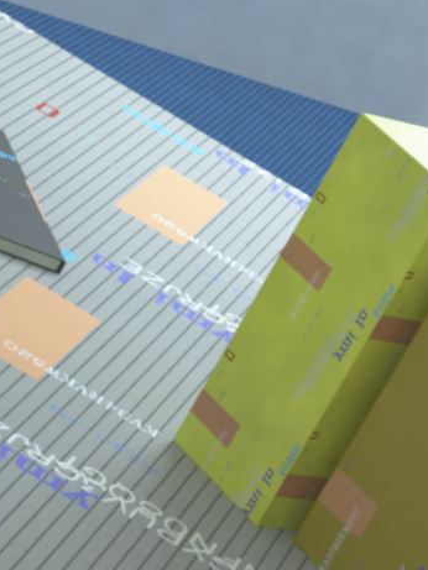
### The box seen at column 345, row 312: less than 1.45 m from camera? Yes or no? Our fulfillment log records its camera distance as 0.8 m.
yes

